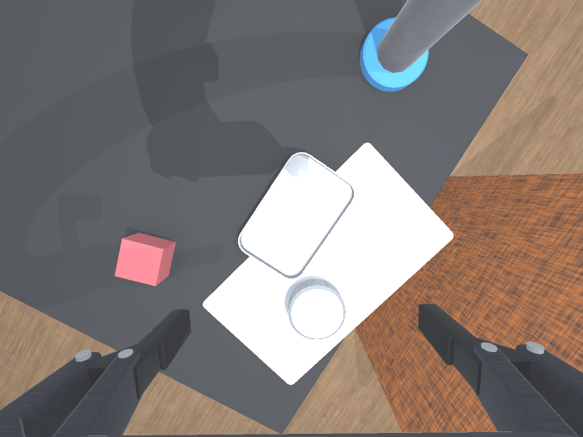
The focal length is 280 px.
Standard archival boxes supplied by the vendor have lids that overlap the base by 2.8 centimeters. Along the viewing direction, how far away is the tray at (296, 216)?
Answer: approximately 42.9 centimeters
